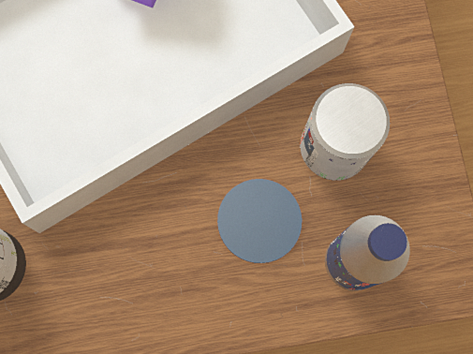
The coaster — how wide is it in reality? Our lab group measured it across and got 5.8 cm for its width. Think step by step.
True size ≈ 5.8 cm (from the question)
There's nothing to calculate: the width is 5.8 cm.
